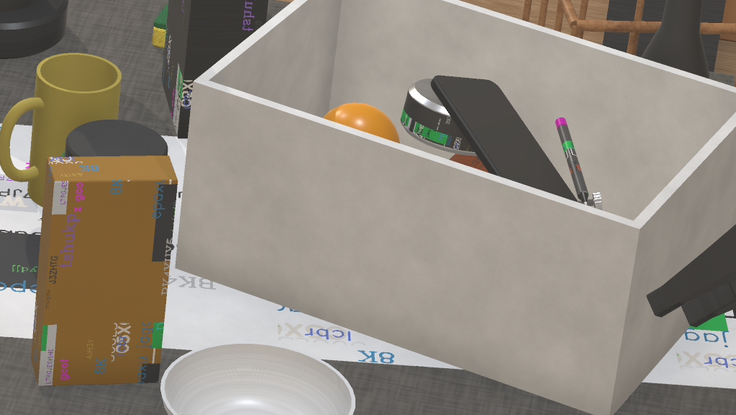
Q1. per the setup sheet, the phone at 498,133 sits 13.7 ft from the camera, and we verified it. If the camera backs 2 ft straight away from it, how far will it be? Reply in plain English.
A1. Going by the figure you gave, it's 15.7 ft.

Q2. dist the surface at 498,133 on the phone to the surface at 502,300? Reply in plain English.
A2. It comes to 0.7 ft.

